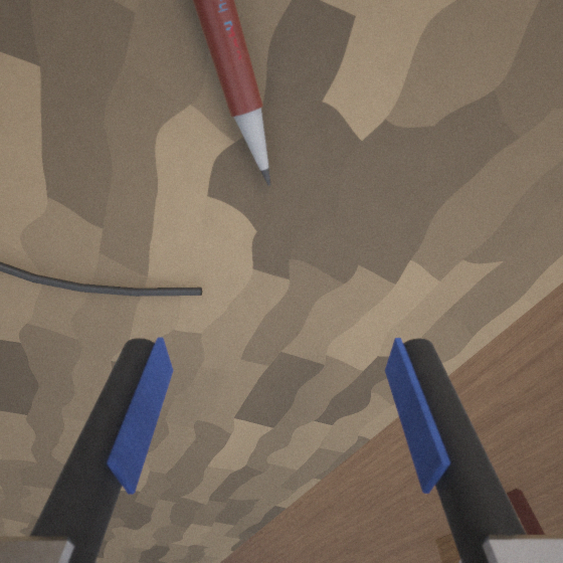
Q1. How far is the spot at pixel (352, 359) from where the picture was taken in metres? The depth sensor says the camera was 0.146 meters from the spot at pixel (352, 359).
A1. 0.146 meters

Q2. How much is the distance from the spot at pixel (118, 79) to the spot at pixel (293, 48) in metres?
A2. approximately 0.044 meters

